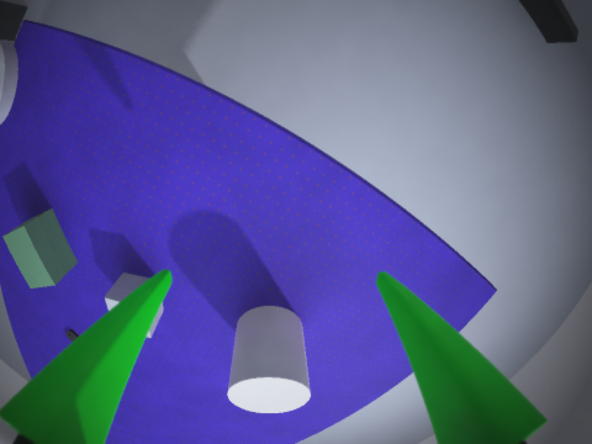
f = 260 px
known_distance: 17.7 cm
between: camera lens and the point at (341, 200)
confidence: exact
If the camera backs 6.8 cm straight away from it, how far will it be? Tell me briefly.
That would be 24.5 cm.
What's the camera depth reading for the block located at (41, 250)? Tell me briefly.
The depth is 13.5 cm.
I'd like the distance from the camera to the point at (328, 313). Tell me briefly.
The camera is 21.9 cm from the point at (328, 313).
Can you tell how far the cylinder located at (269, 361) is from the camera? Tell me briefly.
The depth is 15.7 cm.
